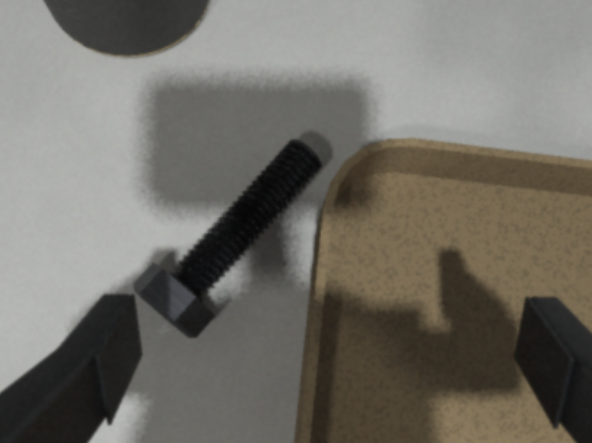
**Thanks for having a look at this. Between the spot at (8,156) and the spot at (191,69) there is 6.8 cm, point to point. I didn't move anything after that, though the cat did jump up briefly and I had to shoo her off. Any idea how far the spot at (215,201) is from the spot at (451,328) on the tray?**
It comes to 8.7 cm.

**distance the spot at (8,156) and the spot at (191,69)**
According to the information above, 6.8 cm.

